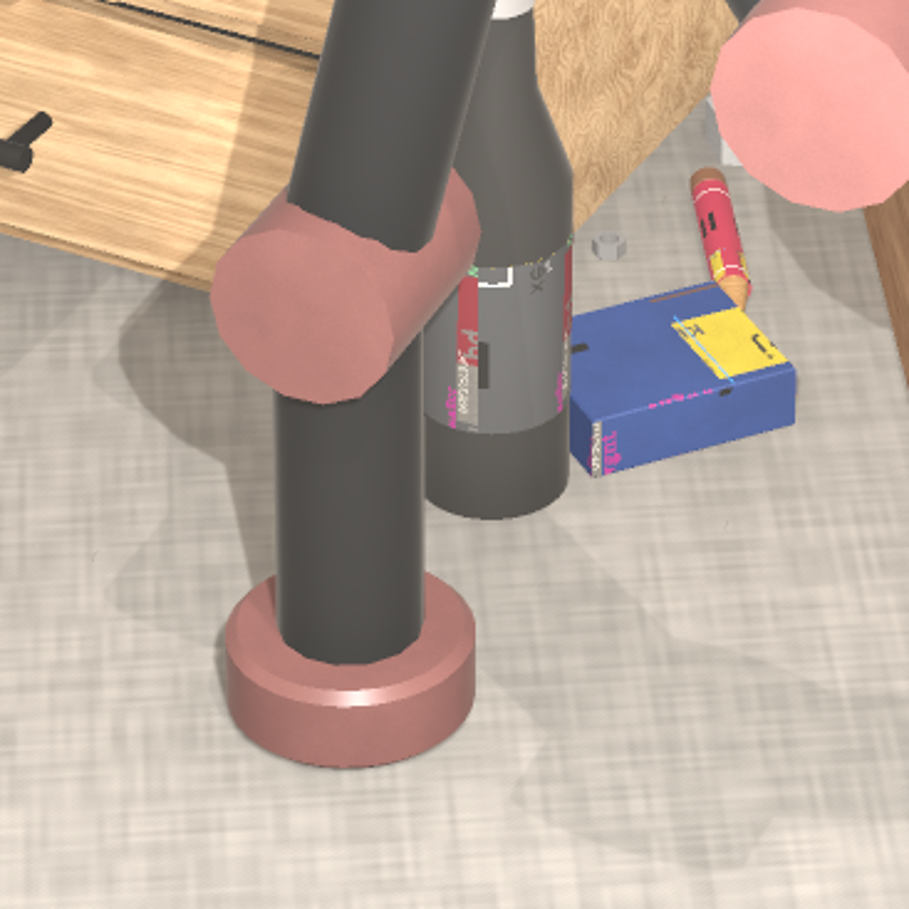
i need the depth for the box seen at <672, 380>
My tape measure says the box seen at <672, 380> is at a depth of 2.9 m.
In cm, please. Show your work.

Distance from the camera: about 290.0 cm (given)
So the depth is 290.0 cm.
